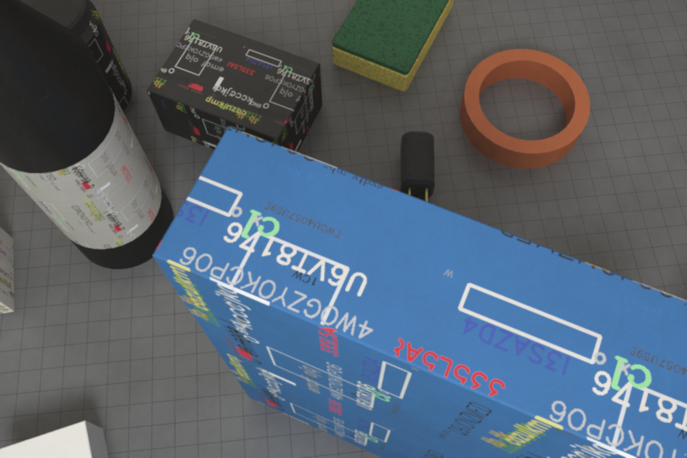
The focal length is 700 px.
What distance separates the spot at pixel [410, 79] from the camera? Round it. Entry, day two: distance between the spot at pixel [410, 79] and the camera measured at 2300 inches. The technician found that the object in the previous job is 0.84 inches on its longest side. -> That 2300 inches doesn't fit this picture. I'd estimate 23 inches.
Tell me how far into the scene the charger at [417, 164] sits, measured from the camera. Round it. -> The depth is 21 inches.
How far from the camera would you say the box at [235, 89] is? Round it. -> I'd say 21 inches.
